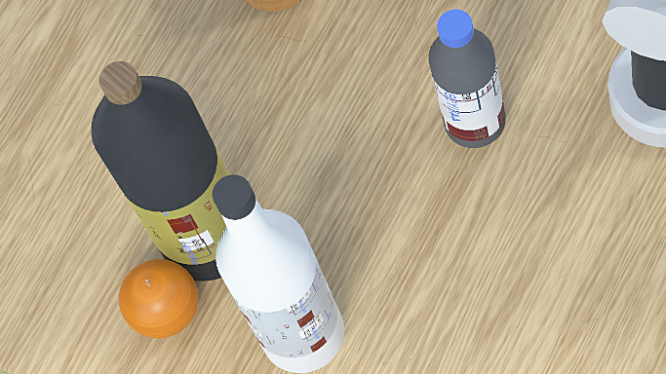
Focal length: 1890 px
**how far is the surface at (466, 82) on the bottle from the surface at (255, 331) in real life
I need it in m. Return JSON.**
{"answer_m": 0.28}

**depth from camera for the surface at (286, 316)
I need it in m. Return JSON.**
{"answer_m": 1.56}

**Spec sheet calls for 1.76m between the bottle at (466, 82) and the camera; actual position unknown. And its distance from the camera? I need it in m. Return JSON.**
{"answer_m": 1.63}

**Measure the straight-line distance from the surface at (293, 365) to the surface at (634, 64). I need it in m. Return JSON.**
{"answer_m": 0.4}

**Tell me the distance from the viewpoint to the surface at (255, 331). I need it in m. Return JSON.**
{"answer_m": 1.61}

